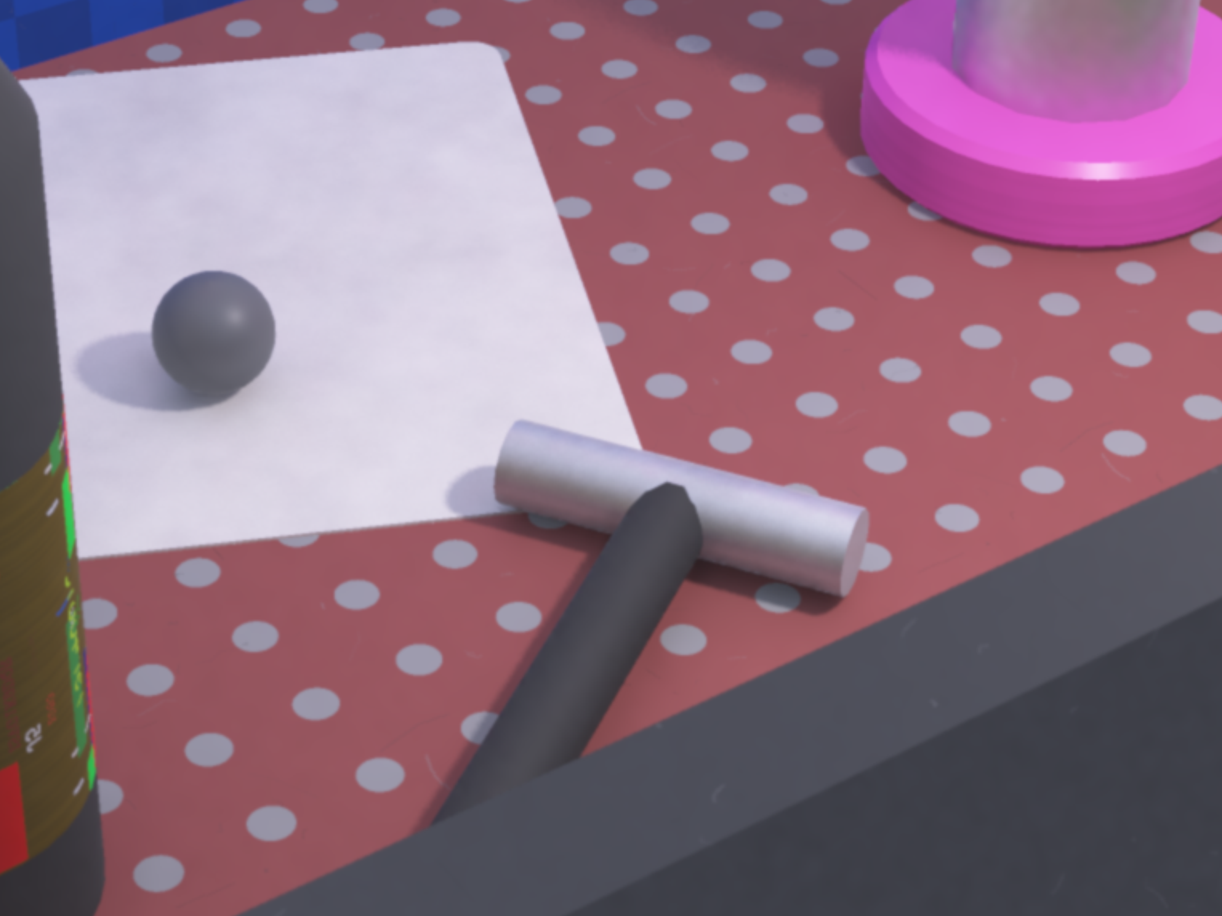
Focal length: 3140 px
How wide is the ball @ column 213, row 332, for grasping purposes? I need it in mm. 39 millimetres.
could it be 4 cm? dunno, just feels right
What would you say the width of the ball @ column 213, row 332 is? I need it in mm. 39 millimetres.
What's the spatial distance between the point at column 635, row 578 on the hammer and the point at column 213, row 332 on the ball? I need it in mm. 170 millimetres.
